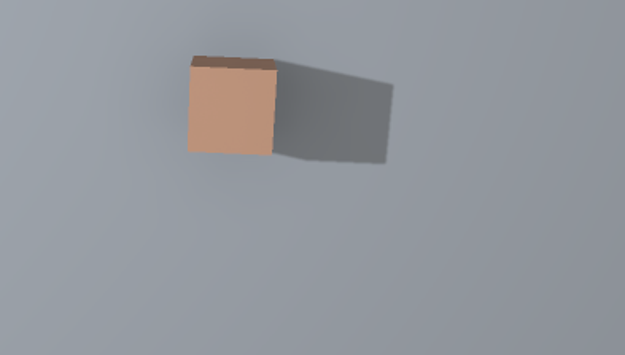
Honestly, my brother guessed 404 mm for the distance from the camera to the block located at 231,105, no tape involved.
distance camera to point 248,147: 331 mm
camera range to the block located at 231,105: 326 mm
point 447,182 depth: 372 mm
